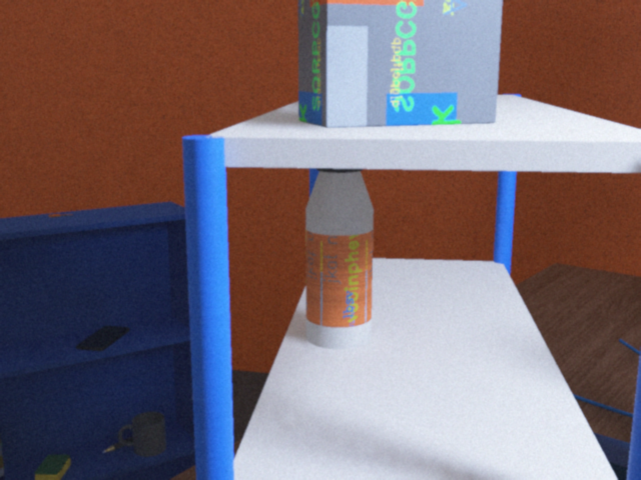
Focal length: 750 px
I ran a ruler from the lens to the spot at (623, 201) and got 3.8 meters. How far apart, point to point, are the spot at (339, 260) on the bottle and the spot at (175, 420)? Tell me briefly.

Straight line: 2.419 meters.

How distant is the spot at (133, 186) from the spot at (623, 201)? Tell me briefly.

2.707 meters

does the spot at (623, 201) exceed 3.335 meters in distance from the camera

Yes

